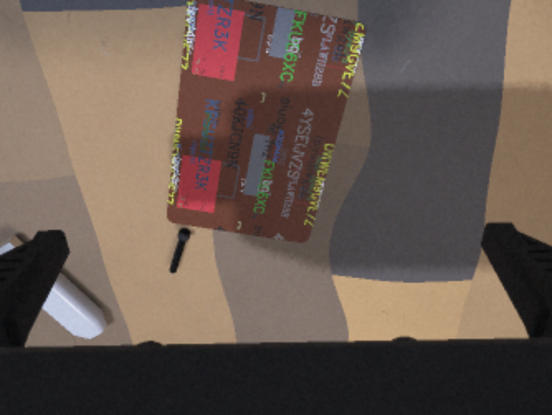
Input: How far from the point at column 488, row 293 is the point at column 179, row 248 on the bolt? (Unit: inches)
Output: 4.9
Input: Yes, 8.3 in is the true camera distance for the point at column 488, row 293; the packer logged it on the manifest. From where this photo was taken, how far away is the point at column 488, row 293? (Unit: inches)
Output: 8.3
